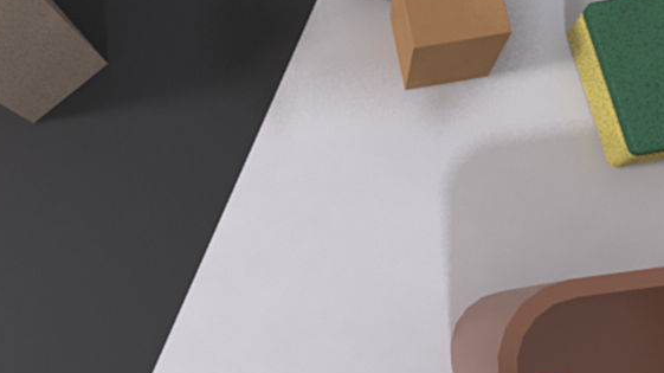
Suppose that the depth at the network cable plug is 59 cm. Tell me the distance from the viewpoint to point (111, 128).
Maybe 25.3 cm.
